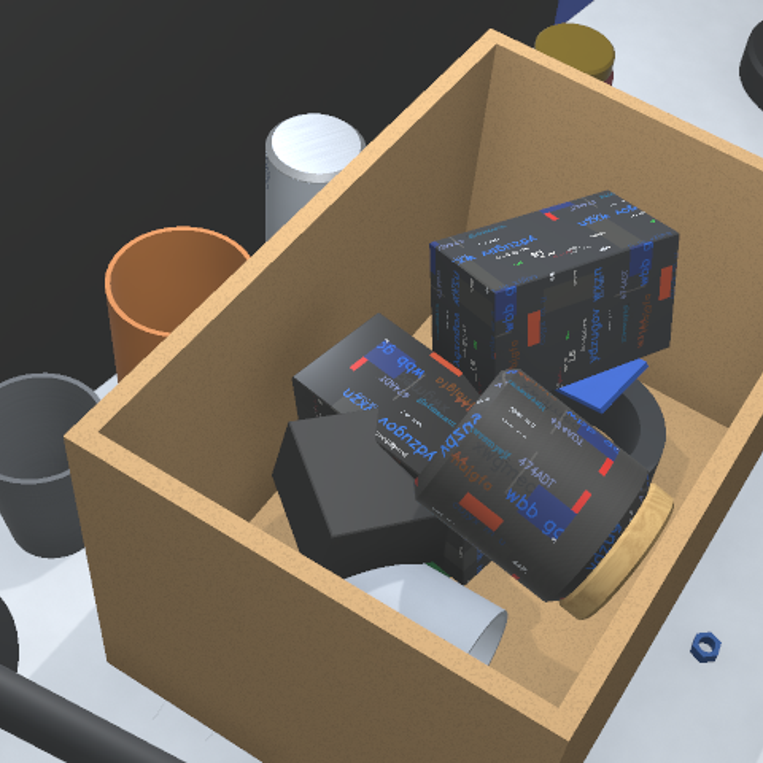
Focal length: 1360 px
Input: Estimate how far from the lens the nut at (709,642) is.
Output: 32.9 in
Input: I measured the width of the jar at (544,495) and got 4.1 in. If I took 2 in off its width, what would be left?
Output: 2.1 in
